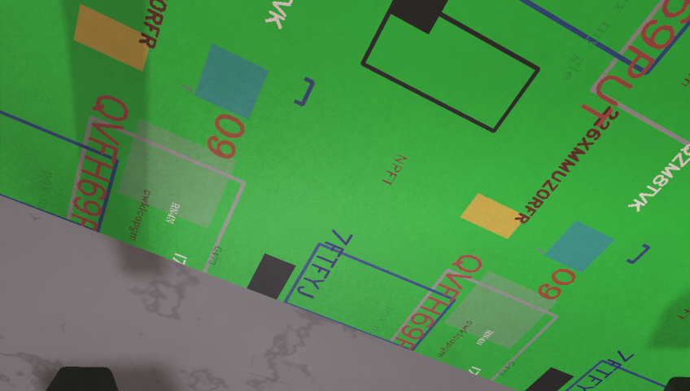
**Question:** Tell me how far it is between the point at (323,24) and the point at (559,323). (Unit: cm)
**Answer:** Approx. 7.8 cm

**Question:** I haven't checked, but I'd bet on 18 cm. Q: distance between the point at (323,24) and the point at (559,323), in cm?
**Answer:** Approx. 7.8 cm

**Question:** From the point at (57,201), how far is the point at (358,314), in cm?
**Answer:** Approx. 6.3 cm

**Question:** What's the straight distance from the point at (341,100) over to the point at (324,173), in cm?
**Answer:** Approx. 1.4 cm

